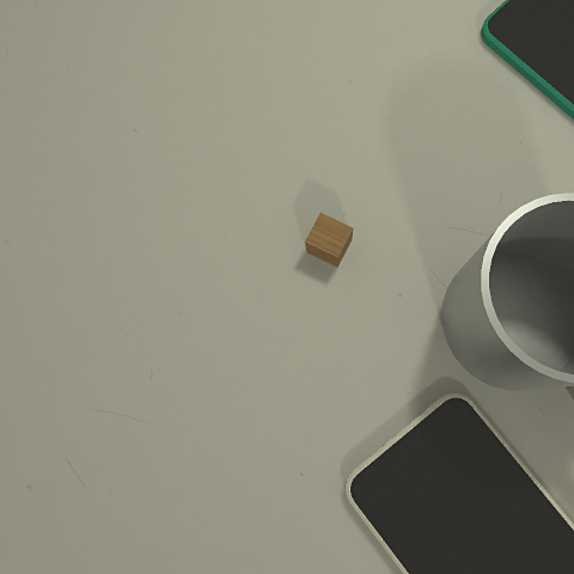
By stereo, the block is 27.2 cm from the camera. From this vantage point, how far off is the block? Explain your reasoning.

Depth ≈ 27.2 cm (from the question)
There's nothing to calculate: the depth is 27.2 cm.
